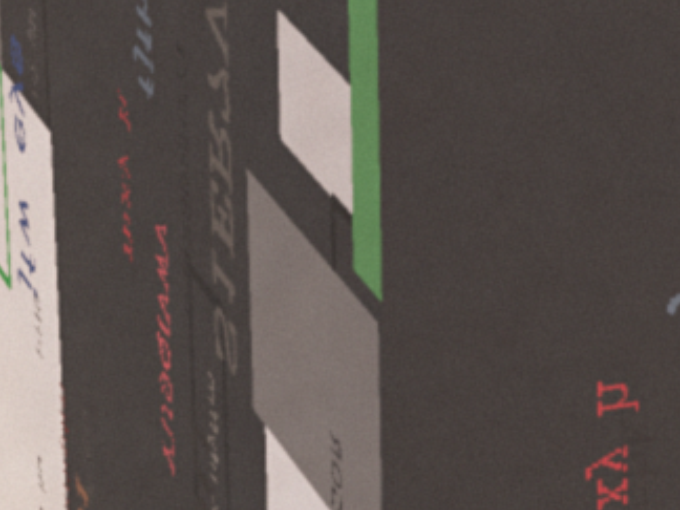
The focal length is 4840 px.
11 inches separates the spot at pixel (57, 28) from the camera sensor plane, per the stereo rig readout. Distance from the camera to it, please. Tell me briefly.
The spot at pixel (57, 28) is at a depth of 11 inches.
